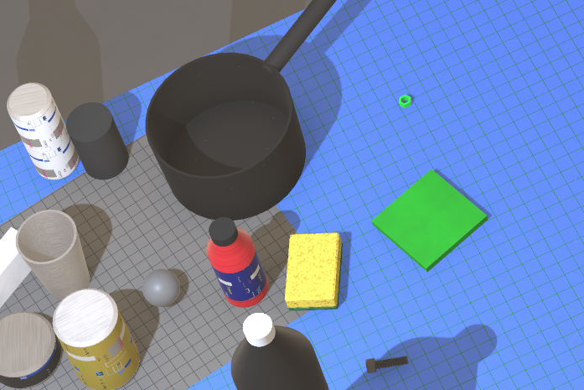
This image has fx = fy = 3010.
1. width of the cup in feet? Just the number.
0.2
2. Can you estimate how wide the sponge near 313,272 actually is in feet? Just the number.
0.2
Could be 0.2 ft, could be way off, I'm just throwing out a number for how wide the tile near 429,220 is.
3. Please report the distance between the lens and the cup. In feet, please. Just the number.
11.3
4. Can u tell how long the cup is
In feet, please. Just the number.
0.3
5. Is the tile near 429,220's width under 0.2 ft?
Nope
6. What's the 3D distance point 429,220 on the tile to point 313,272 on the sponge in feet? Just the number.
0.5
